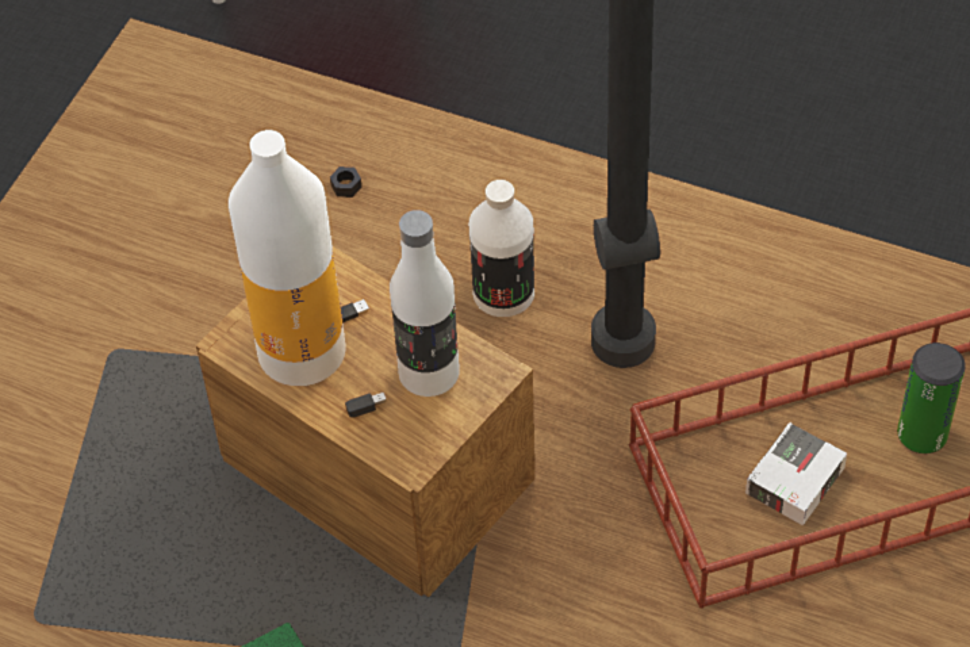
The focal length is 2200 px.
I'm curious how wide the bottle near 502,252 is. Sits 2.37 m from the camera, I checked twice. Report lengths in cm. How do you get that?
Depth = 237.0 cm (from the question)
Endpoints: (471, 248), (533, 248)
Apparent size = 533 − 471 = 62 px
True size = depth × apparent size / focal length = 237.0 × 62 / 2200 = 6.7 cm
